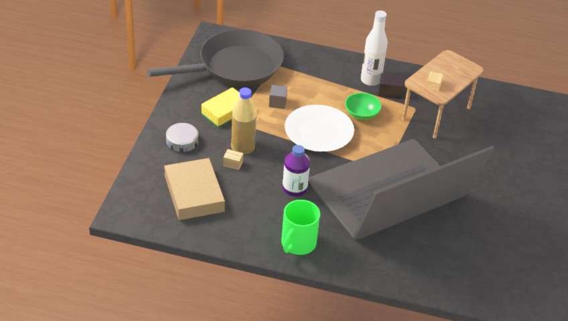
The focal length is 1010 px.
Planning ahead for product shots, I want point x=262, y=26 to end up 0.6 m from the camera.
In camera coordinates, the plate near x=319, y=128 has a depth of 2.8 m.
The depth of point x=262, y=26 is 4.5 m.
